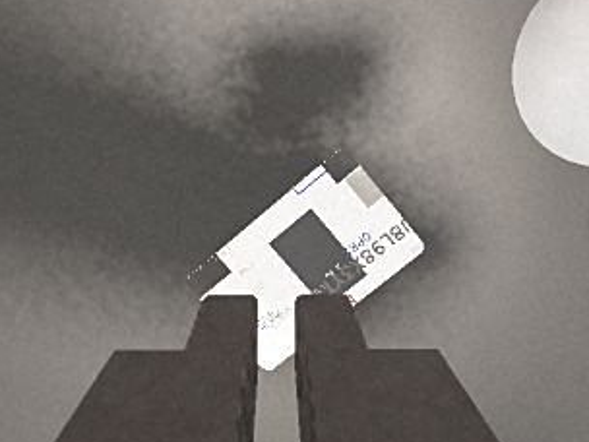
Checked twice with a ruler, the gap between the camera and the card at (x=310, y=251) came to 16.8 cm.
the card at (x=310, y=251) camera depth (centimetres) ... 16.8
